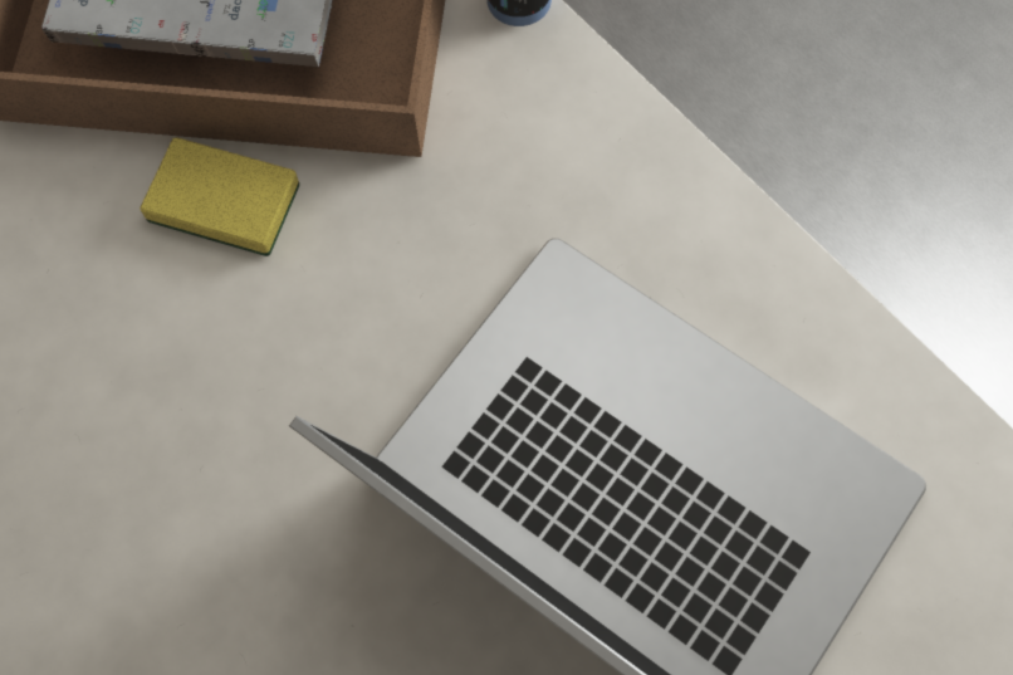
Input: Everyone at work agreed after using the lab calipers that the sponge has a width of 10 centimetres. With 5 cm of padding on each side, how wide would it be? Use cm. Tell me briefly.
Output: That comes to 20 cm.
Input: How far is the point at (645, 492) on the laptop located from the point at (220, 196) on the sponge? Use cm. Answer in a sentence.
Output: Between the point at (645, 492) on the laptop and the point at (220, 196) on the sponge, the distance is 54.9 cm.
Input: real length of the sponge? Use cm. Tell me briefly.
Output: Along its longest axis, the sponge measures 15.1 cm.
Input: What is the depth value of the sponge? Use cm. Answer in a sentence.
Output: The distance between the lens and the sponge is 144.7 cm.
